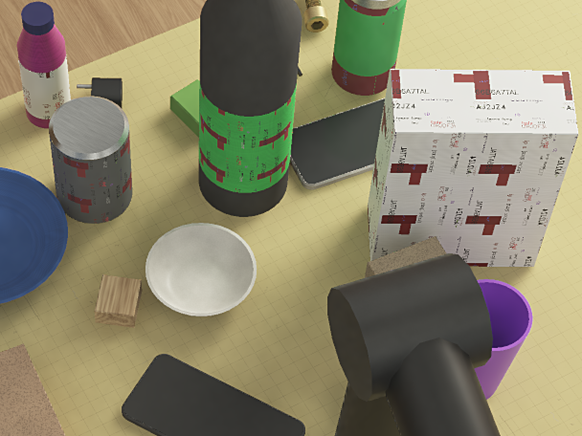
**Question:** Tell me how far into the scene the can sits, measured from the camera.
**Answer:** Around 1.48 metres.

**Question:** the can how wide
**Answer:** Just about 0.07 metres.

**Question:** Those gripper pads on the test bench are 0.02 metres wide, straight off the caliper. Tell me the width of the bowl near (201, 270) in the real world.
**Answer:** I'd put it at 0.1 metres.

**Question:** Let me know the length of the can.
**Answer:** 0.12 metres or so.

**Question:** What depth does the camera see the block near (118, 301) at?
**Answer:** It's 1.5 metres away.

